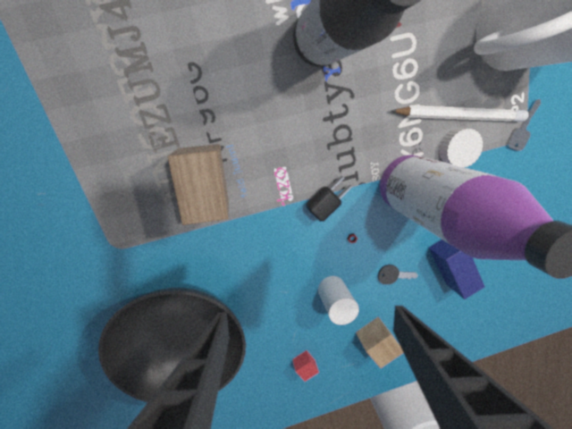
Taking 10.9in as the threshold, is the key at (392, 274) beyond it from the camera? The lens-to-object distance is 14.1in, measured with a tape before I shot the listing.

Yep.

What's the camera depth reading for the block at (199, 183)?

Around 9.5in.

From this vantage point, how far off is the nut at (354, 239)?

Around 13.2in.

